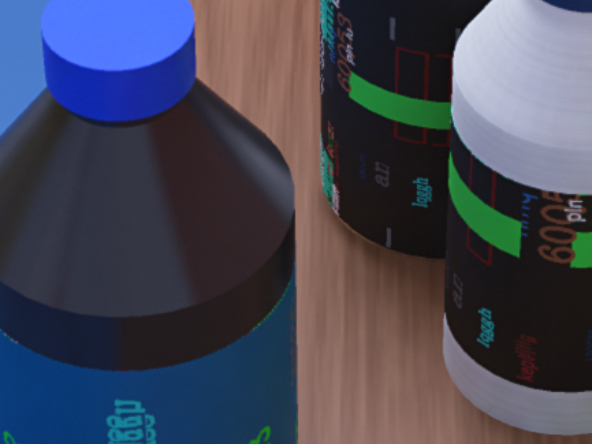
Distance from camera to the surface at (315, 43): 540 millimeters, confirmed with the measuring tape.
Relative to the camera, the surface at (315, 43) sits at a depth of 540 millimeters.
